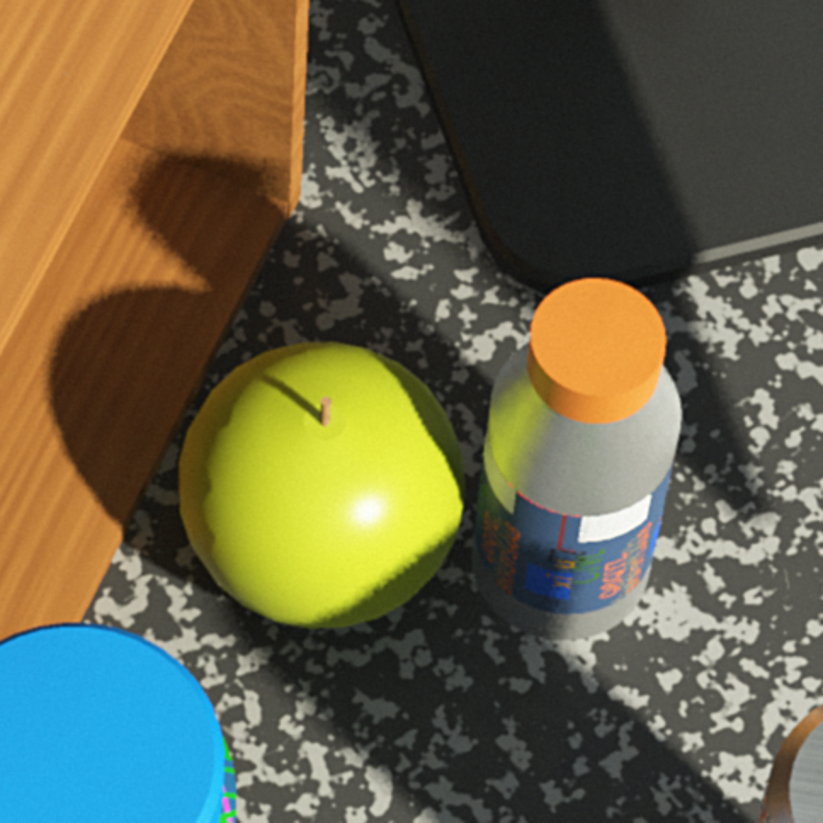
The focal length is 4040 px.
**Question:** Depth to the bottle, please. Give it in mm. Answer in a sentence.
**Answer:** Along the camera's viewing axis, the bottle is 914 mm out.

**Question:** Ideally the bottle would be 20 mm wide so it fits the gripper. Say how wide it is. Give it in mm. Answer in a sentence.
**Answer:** The width of the bottle is 43 mm.

